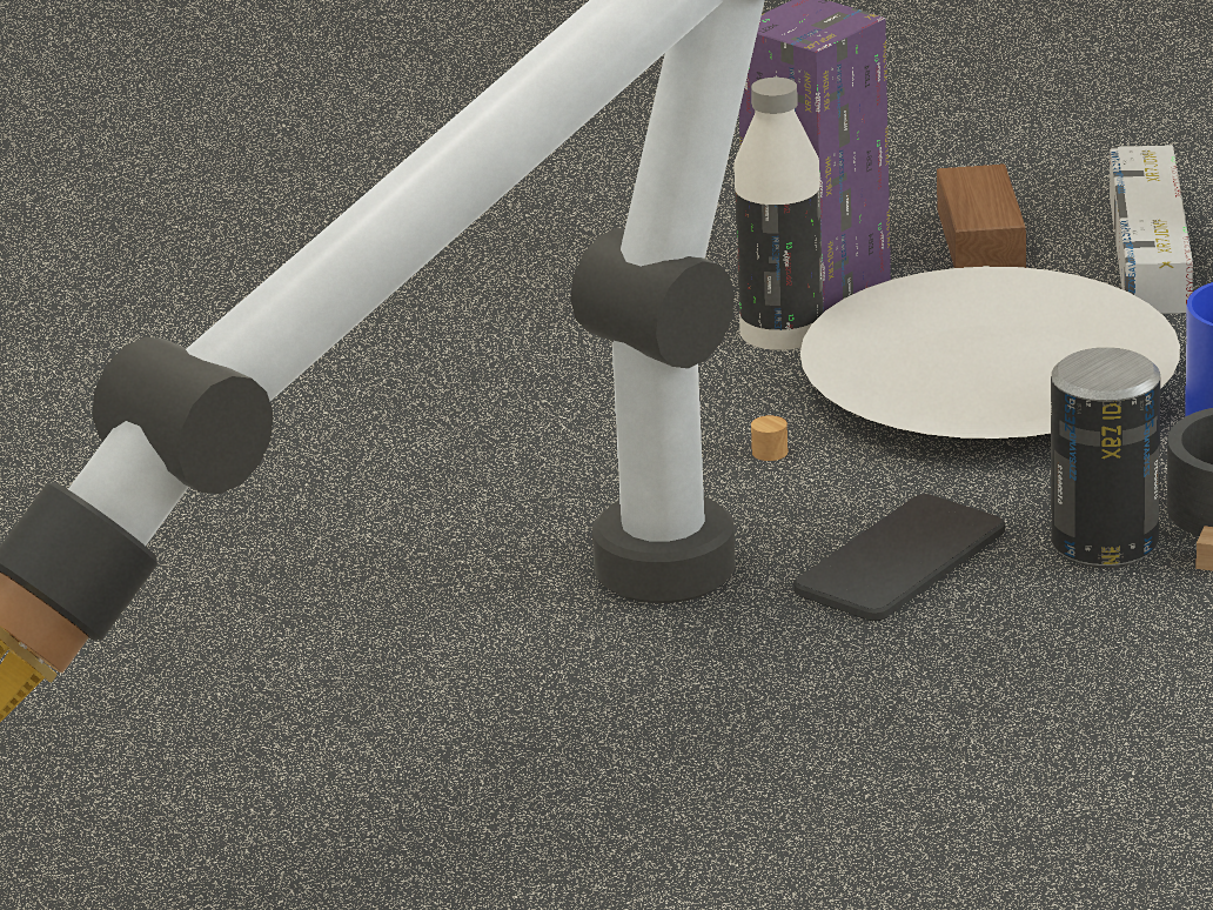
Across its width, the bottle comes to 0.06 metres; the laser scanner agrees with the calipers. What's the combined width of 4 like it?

0.24 metres

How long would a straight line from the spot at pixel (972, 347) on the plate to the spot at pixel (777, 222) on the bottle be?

Approx. 0.17 metres

